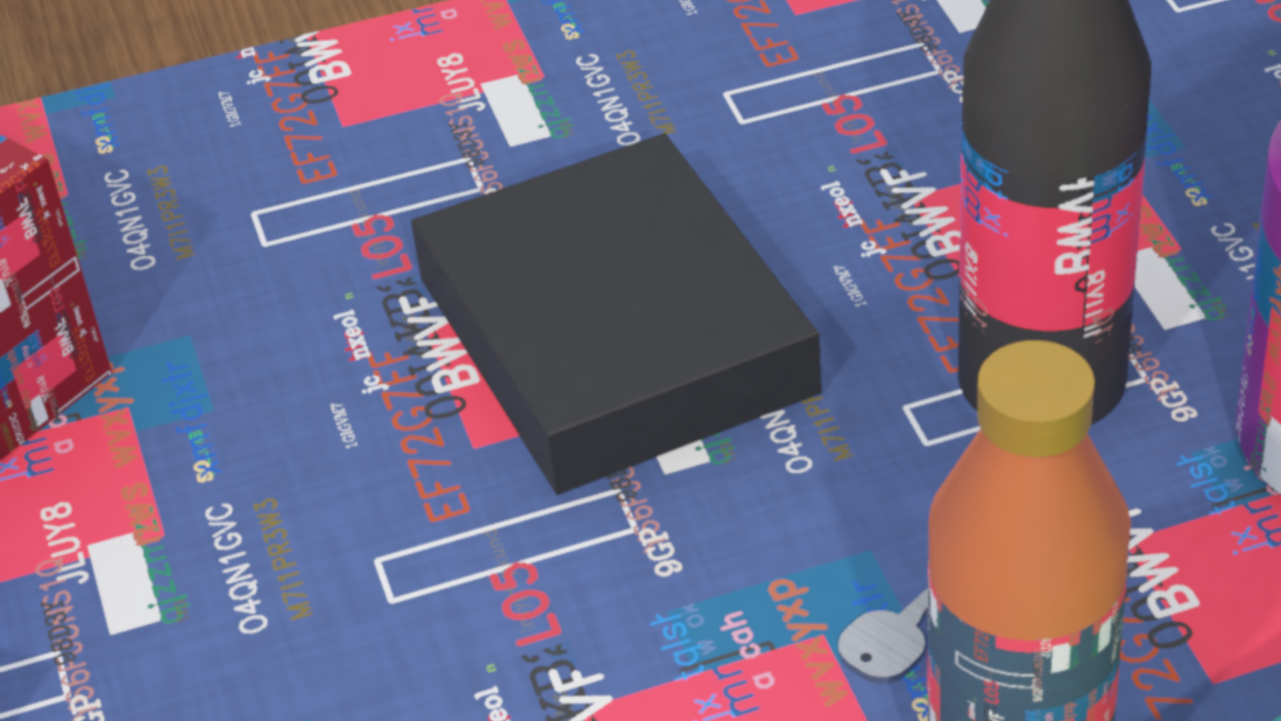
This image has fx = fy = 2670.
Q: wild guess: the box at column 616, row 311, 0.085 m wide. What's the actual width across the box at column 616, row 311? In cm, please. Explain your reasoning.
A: Depth ≈ 94.0 cm
Endpoints: (473, 361), (757, 252)
Size in pixels = √((757 − 473)² + (361 − 252)²) = 304 px
Actual size = depth × size in pixels ÷ focal length = 94.0 × 304 ÷ 2670 = 10.7 cm
